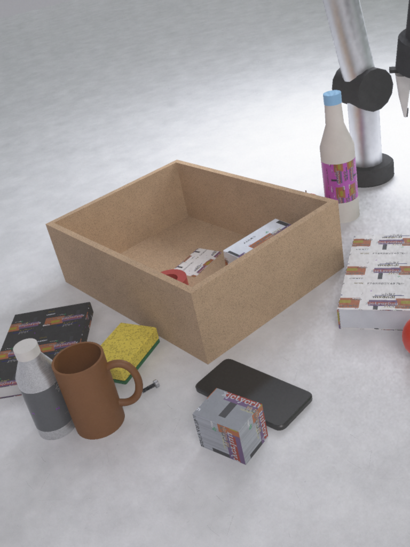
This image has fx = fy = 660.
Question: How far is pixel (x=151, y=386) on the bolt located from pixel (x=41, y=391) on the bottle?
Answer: approximately 15.3cm

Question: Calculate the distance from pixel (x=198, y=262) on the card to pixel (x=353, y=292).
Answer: approximately 32cm

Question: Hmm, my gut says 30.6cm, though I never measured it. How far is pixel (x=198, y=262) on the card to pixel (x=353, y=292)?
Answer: approximately 32cm

